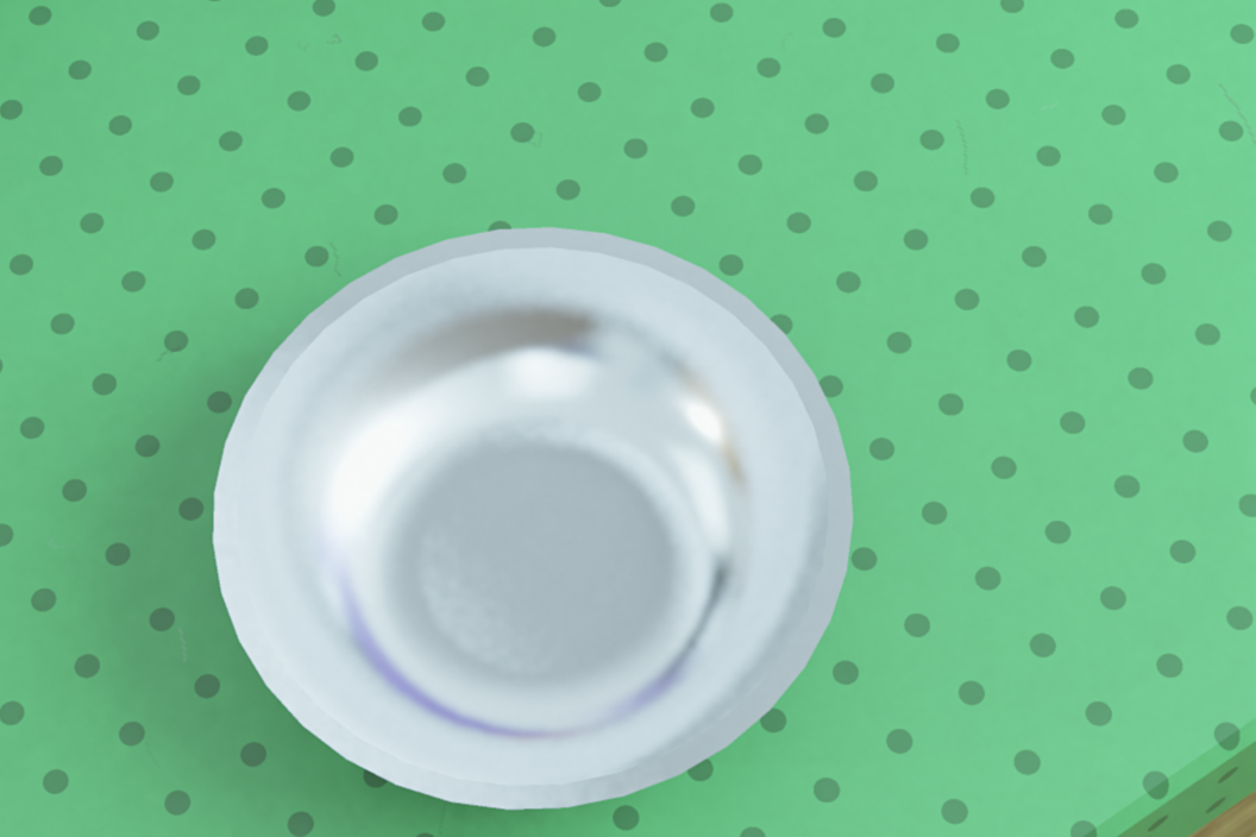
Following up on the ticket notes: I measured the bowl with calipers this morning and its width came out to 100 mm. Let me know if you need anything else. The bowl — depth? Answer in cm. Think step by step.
Actual size = 10.0 cm (from the question)
Edges: (215, 531), (850, 505)
Apparent size = sqrt((850 - 215)^2 + (531 - 505)^2) = 636 px
Focal length ≈ 3290 px
Distance from the camera = focal length * actual size / apparent size = 3290 * 10.0 / 636 = 51.7 cm
